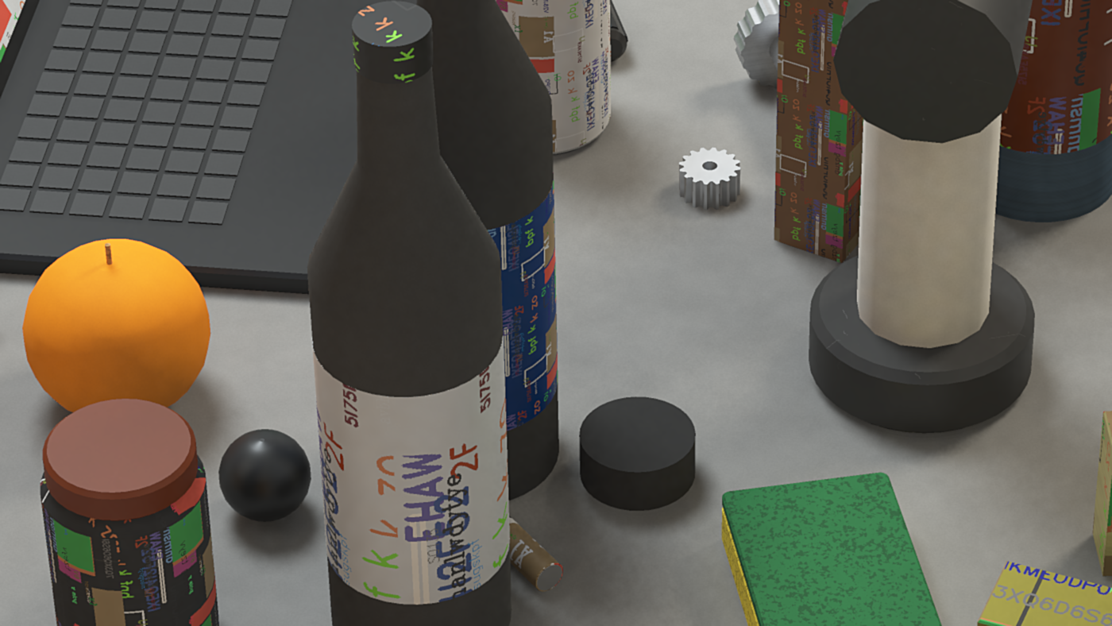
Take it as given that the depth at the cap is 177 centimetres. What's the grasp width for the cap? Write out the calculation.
Depth ≈ 177.0 cm (your figure)
Edge pixels: (580, 453), (695, 453)
Apparent size = 695 − 580 = 115 px
Focal length ≈ 4110 px
Physical size = depth × apparent size / focal length = 177.0 × 115 / 4110 = 5.0 cm
